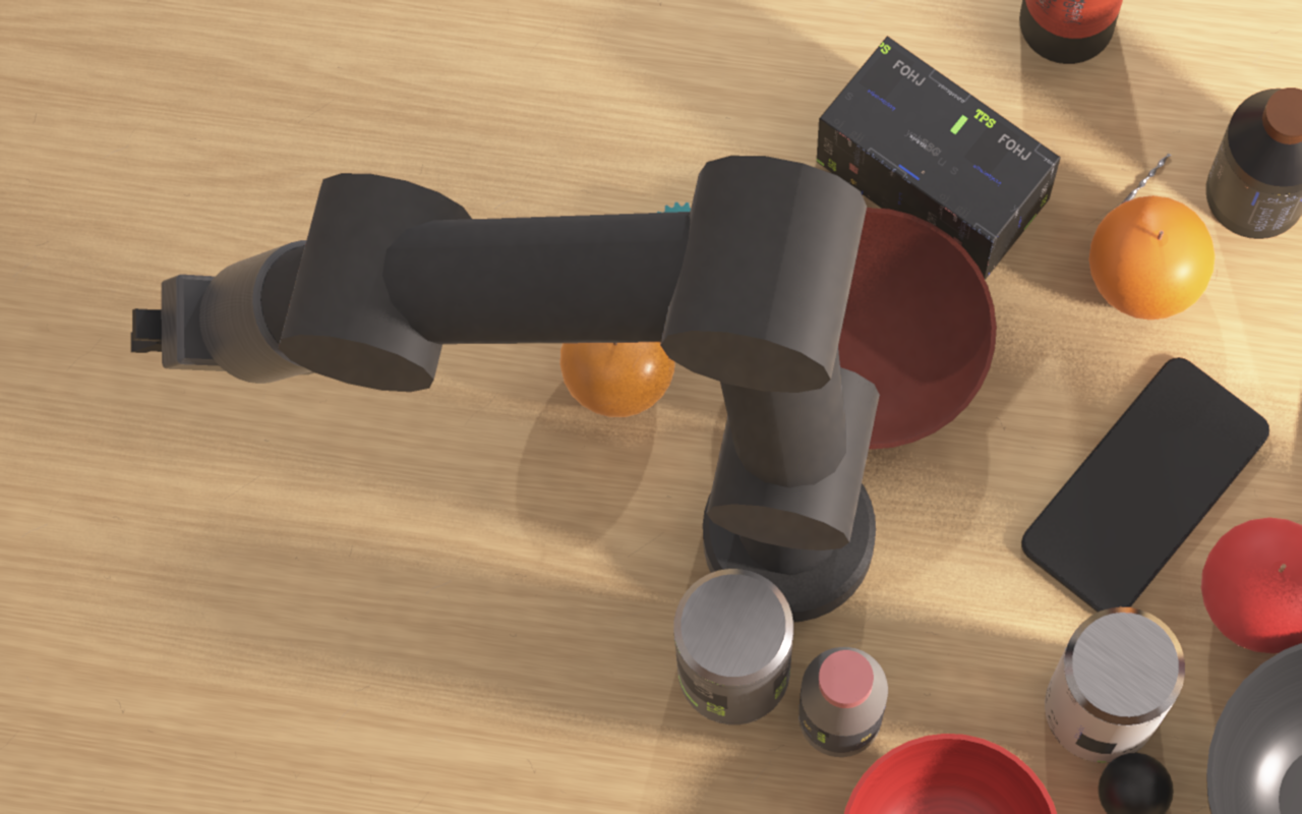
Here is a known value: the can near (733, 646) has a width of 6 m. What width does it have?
That 6 m doesn't fit this picture. I'd estimate 6 centimetres.
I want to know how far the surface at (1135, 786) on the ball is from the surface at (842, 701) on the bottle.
18 centimetres
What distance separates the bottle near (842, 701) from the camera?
168 centimetres
